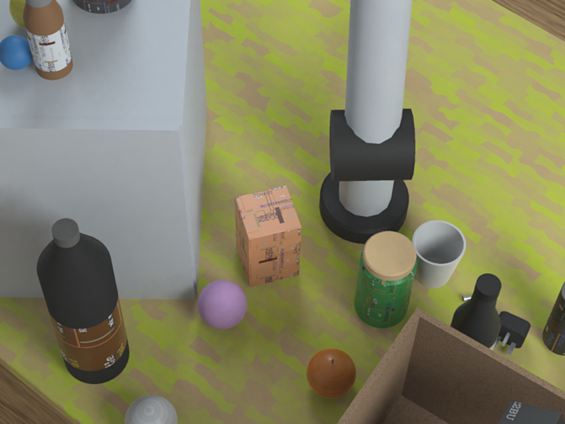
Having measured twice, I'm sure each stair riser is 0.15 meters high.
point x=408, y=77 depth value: 1.87 meters
